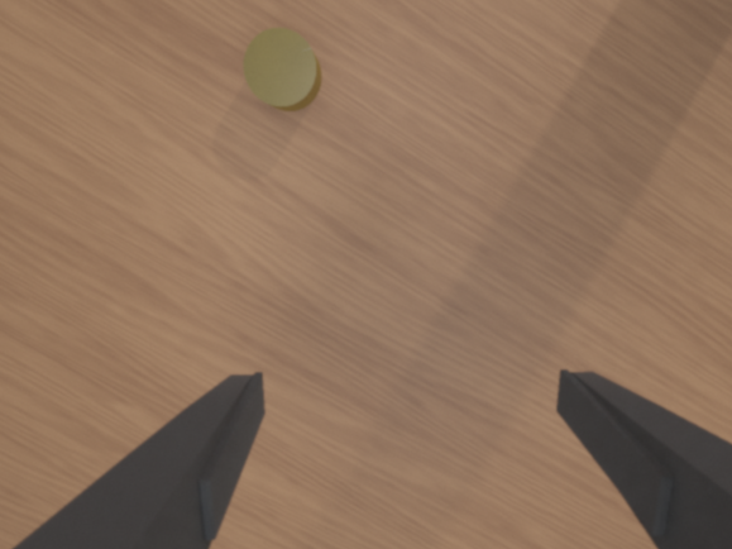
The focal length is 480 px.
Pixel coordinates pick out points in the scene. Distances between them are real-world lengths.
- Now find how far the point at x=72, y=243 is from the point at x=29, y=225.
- 28 mm
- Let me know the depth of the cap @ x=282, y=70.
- 253 mm
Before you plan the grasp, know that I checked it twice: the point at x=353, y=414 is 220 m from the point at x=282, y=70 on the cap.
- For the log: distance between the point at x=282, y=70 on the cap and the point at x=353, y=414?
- Roughly 220 mm. The 220 m figure must have the wrong number or unit.
